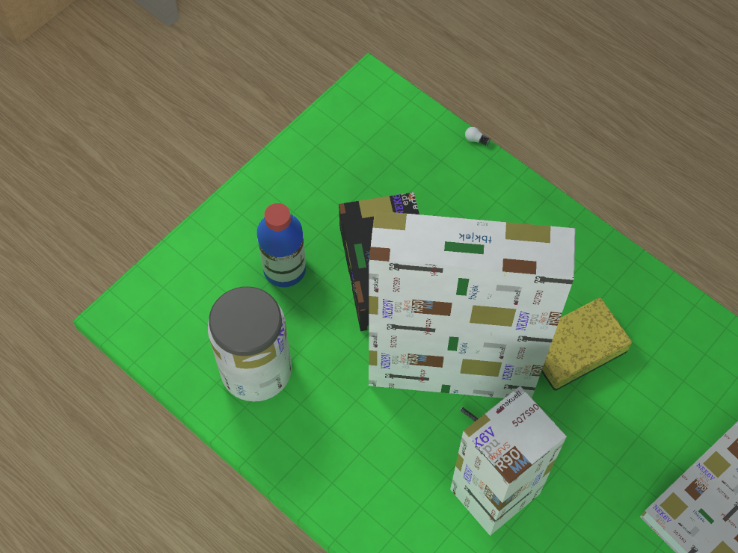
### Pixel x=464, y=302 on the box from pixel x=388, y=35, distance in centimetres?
152.3

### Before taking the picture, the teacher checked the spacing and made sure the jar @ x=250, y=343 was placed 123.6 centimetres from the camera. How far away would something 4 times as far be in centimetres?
494.4

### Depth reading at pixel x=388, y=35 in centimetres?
253.9

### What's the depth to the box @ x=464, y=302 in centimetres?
114.5

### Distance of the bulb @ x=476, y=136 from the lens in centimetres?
151

